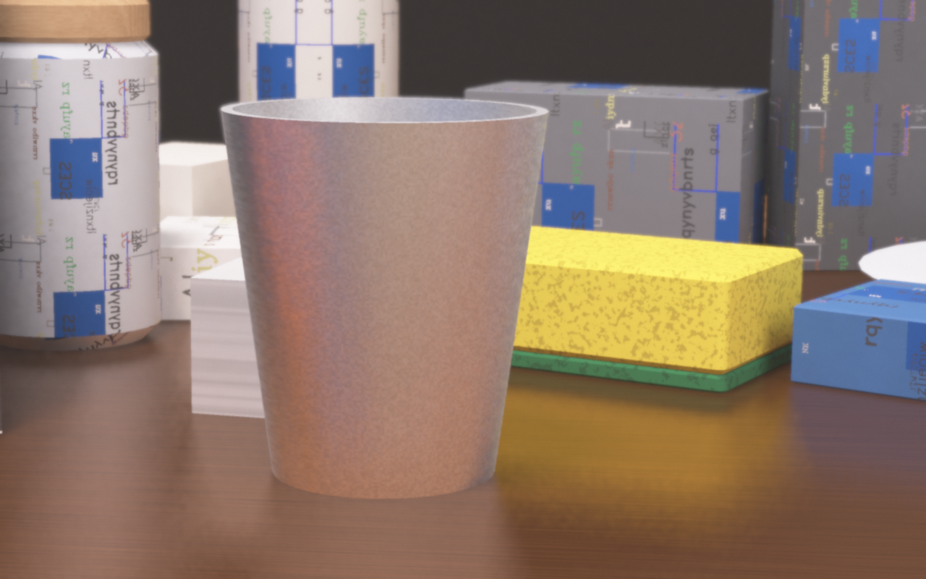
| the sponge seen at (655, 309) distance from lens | 645 millimeters |
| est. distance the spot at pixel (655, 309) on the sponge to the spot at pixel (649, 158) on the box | 250 millimeters |
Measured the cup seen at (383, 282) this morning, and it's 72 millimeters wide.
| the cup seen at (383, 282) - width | 72 millimeters |
